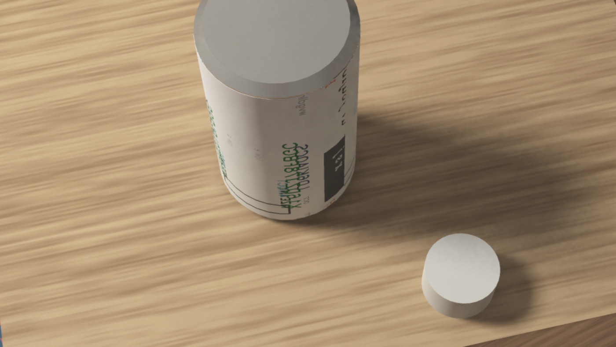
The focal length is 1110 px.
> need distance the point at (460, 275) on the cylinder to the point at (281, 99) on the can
approximately 128 mm
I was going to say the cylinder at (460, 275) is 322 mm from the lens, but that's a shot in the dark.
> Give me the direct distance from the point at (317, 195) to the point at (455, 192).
approximately 71 mm
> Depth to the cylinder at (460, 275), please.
approximately 492 mm
